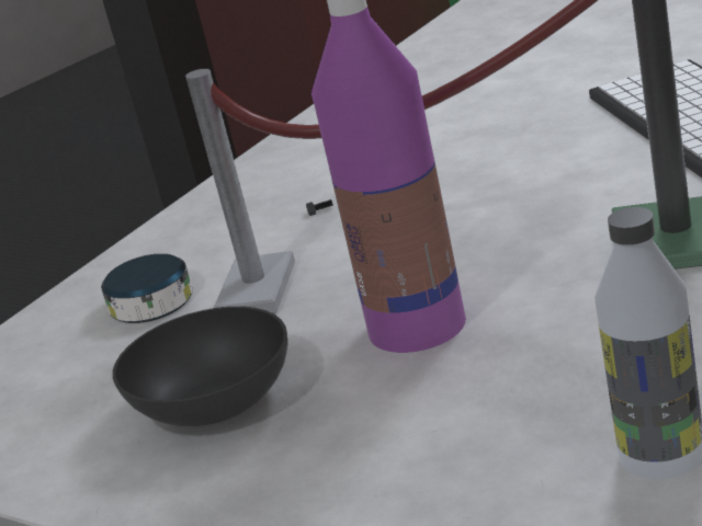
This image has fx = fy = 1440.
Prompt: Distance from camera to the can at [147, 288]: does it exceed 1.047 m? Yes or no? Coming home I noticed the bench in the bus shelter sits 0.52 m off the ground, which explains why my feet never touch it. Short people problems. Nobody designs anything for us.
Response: Yes.

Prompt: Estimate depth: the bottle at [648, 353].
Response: 0.961 m.

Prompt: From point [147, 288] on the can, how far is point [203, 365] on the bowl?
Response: 0.14 m.

